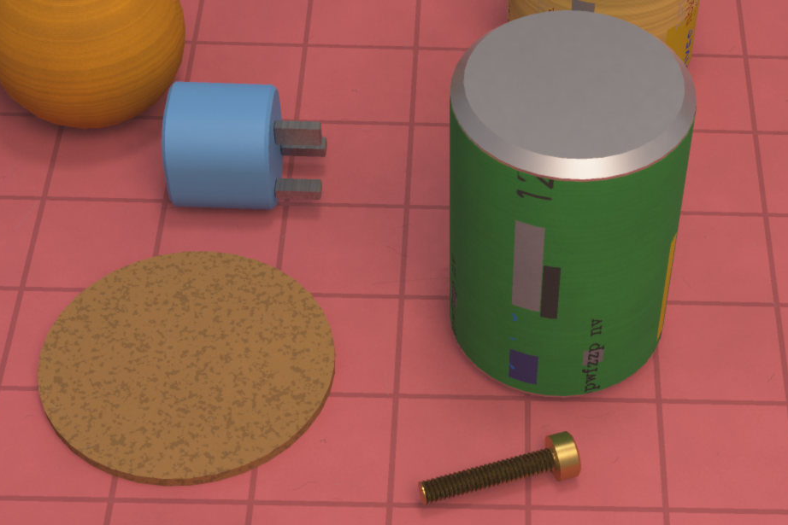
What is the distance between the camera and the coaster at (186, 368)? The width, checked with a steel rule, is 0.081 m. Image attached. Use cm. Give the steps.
Real size ~ 8.1 cm, as given
Opposite edges: (38, 368), (334, 368)
Size in pixels = 334 - 38 = 296 px
Focal length ~ 1710 px
Depth = focal length * real size / size in pixels = 1710 * 8.1 / 296 = 46.8 cm
